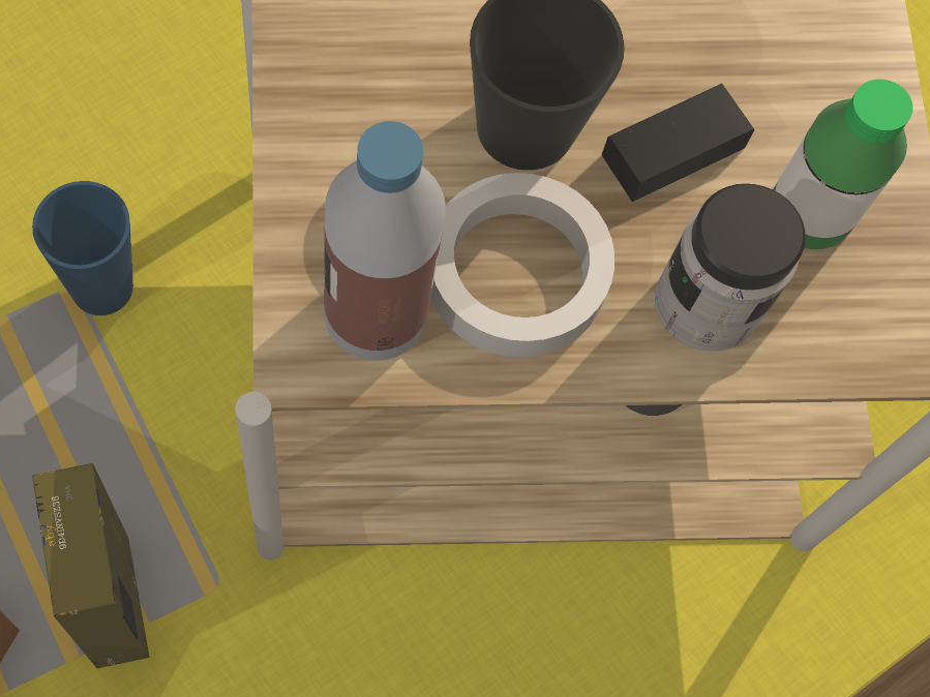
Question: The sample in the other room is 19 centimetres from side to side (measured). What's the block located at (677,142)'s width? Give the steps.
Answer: Distance ≈ 85.7 cm
Opposite edges: (663, 111), (692, 172)
Size in the image = sqrt((692 - 663)^2 + (172 - 111)^2) = 68 px
Focal length ≈ 1480 px
True size = distance * size in the image / focal length = 85.7 * 68 / 1480 = 3.9 cm
